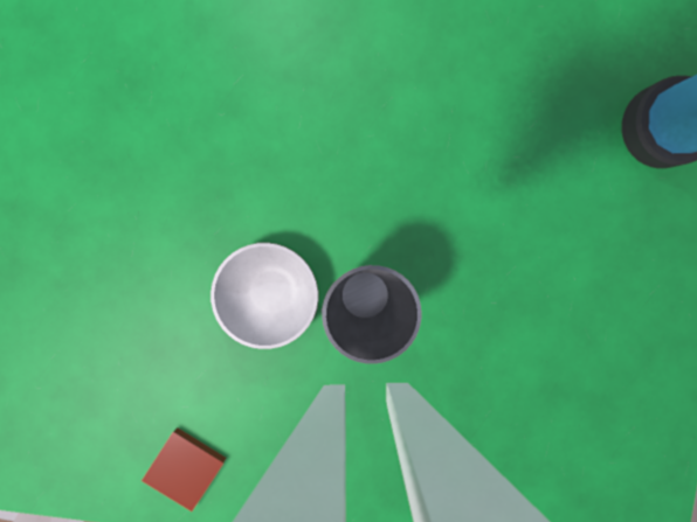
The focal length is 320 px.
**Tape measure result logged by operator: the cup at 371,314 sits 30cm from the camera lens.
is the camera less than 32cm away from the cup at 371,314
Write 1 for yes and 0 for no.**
1

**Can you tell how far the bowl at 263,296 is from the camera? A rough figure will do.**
30cm.

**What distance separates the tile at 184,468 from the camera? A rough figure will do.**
30cm.

